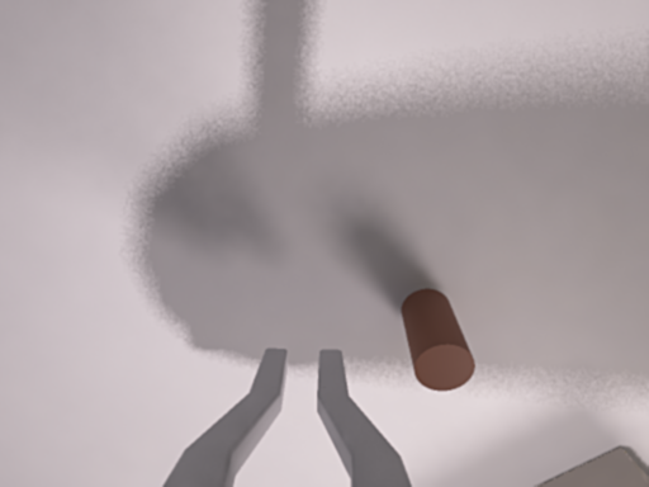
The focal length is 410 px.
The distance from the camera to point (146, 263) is 16.6 cm.
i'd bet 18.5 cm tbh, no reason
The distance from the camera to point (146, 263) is 16.6 cm.
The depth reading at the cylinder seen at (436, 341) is 13.6 cm.
